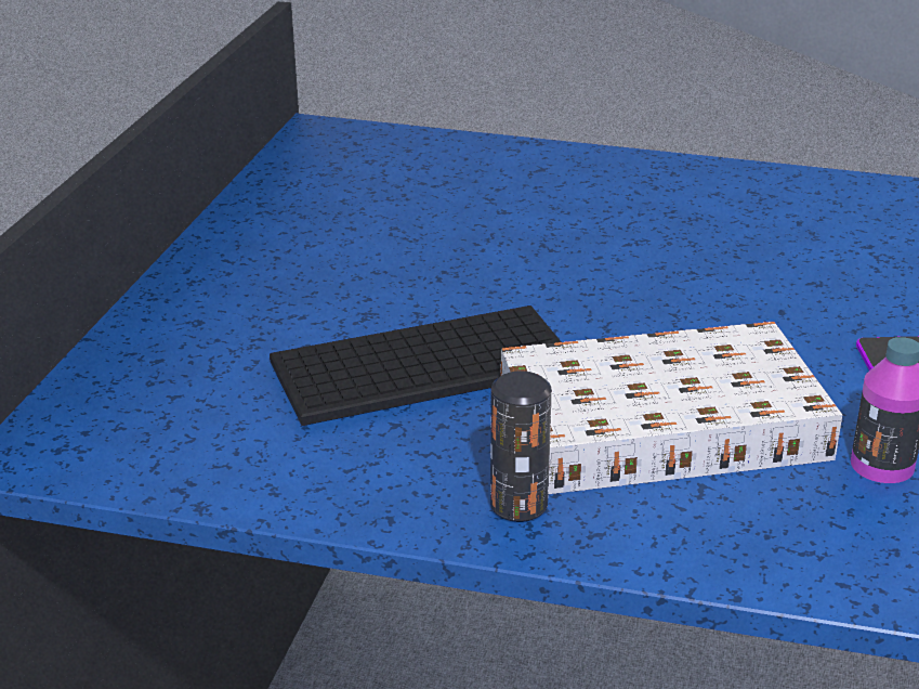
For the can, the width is 0.05 meters.
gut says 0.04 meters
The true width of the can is 0.05 meters.
